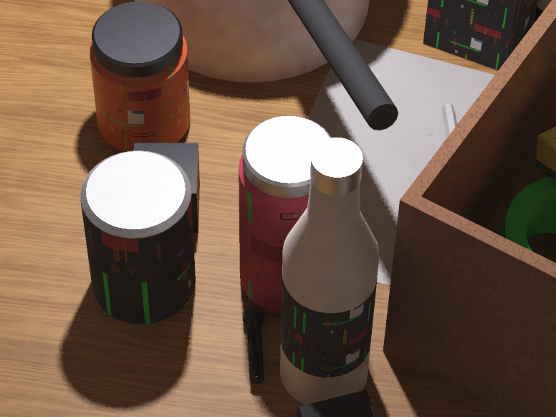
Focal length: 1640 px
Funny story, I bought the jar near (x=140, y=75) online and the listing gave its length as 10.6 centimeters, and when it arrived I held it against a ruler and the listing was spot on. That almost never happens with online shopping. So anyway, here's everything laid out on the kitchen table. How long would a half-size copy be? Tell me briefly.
That comes to 5.3 centimeters.

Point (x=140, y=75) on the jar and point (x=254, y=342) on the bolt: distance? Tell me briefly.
20.9 centimeters

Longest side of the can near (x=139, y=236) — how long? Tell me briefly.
It's 12.5 centimeters long.

